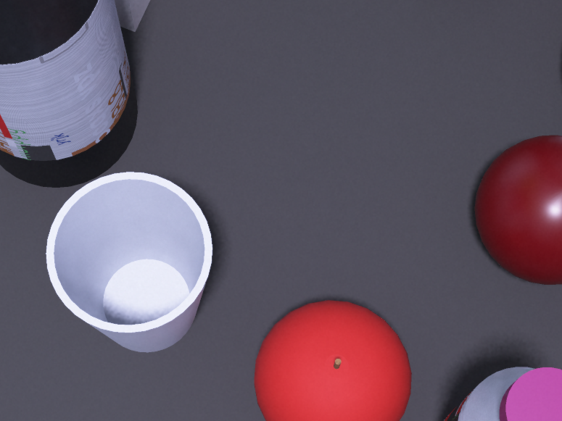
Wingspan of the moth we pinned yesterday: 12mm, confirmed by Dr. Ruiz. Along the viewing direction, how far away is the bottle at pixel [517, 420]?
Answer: 463mm.
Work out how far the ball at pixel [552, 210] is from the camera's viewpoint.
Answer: 571mm.
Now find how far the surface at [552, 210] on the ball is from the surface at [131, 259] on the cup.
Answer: 191mm.
